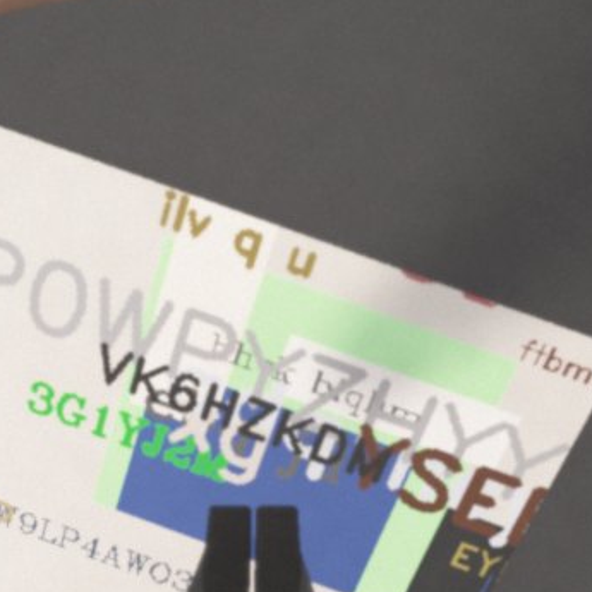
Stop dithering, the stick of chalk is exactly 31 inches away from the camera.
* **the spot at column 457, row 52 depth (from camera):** 4 inches
